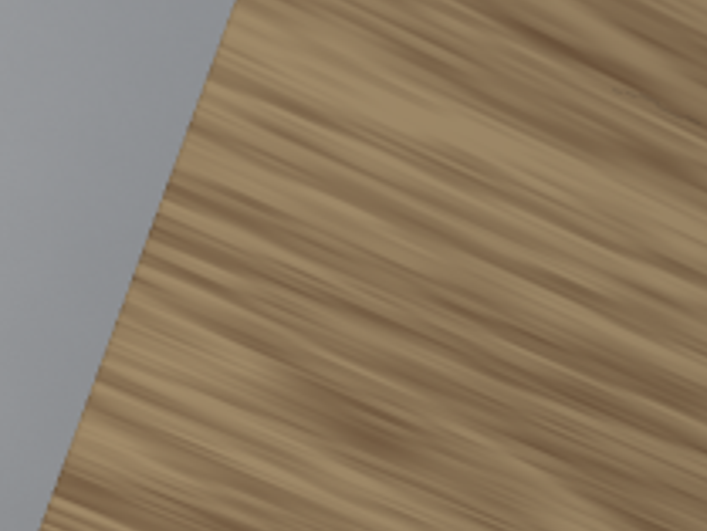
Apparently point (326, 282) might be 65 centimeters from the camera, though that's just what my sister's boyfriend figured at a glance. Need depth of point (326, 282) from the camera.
Maybe 20.4 centimeters.
